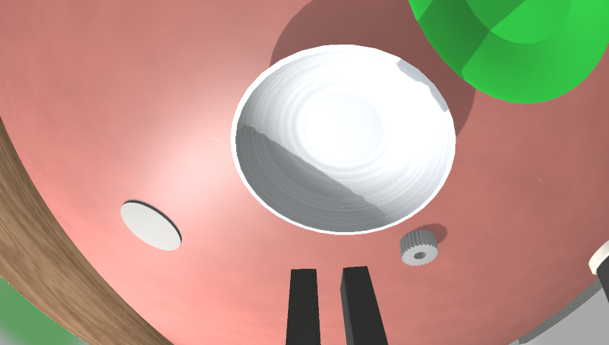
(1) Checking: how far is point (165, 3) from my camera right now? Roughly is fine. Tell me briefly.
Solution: Approximately 14cm.
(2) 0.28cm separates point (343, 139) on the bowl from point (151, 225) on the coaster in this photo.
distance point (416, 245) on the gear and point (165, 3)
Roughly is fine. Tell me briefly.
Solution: The distance is about 28cm.
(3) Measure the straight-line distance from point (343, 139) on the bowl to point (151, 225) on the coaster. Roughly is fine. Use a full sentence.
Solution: I think there's been a mix-up: it looks like 25cm, not 0.28cm.
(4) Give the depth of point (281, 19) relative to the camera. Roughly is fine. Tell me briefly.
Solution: The depth is 15cm.
